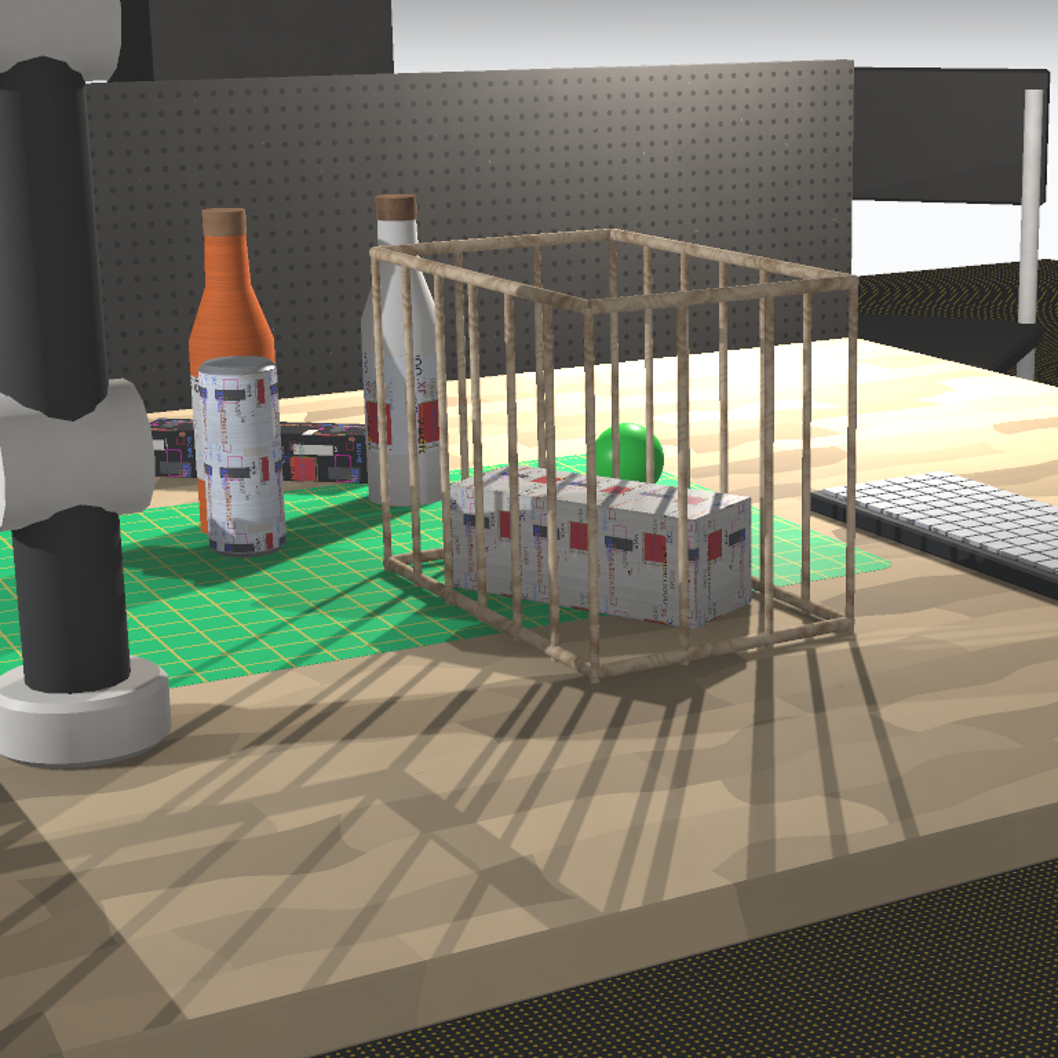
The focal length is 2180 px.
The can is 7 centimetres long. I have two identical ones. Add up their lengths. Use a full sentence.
That would be 14 centimetres.
